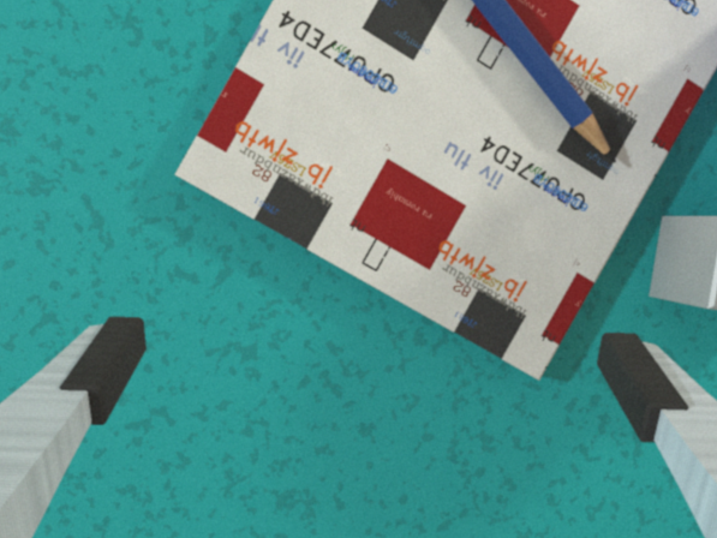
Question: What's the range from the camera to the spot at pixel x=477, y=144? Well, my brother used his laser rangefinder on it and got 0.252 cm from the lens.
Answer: That 0.252 cm doesn't fit this picture. I'd estimate 0.252m.

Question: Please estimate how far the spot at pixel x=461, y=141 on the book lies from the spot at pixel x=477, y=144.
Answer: About 0.006m.

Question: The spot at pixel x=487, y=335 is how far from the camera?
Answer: About 0.258m.

